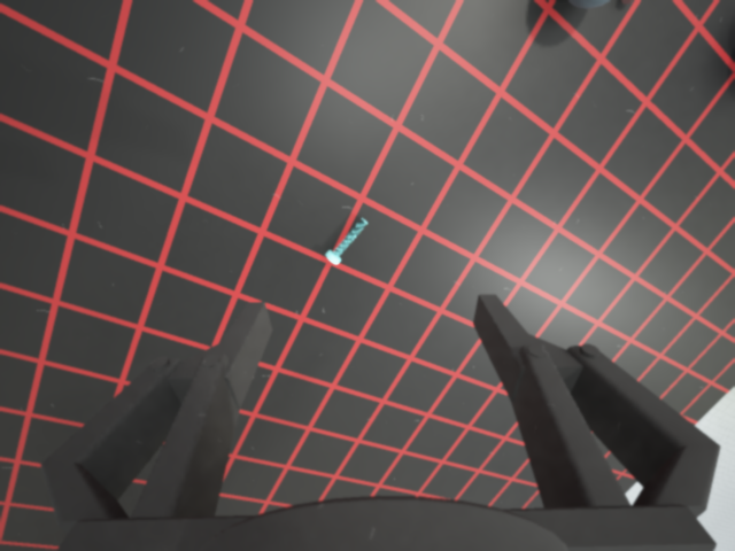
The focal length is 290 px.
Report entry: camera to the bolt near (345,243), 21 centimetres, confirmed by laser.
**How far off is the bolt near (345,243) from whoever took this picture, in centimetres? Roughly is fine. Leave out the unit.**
21

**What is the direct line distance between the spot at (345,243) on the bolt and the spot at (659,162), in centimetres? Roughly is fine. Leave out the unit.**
26

